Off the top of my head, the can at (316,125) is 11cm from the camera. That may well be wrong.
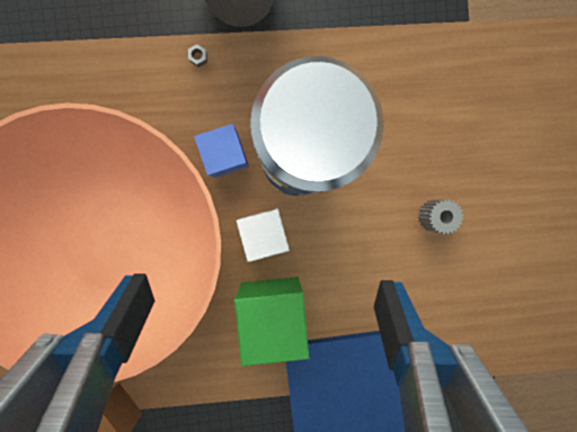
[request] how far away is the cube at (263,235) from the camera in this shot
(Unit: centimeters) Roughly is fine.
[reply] 23
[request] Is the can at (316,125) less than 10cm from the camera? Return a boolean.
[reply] false
